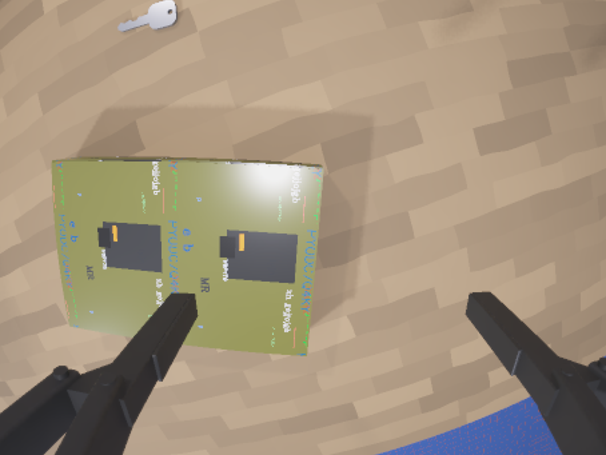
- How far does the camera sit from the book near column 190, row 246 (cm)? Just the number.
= 22
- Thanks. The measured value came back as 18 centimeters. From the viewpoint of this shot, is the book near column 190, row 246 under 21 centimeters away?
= Yes.
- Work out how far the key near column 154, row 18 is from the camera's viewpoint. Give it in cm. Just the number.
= 17
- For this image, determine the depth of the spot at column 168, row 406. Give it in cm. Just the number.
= 23
